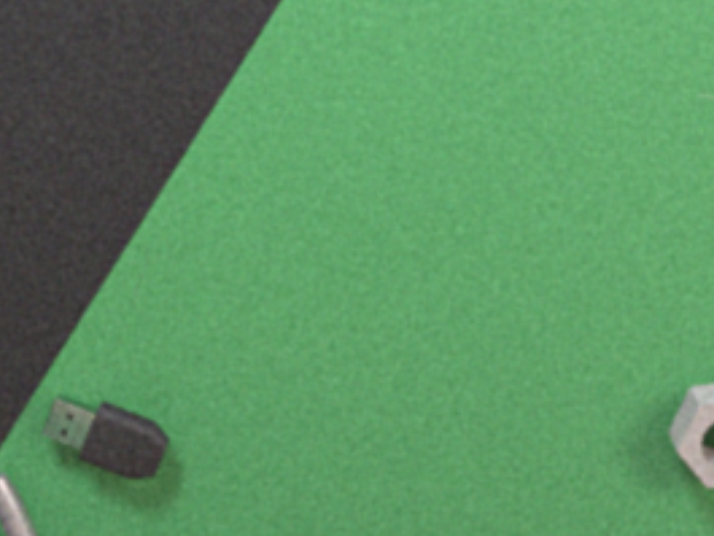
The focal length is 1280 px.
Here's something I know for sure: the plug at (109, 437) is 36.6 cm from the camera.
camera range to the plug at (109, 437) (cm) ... 36.6
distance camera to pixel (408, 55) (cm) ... 33.9
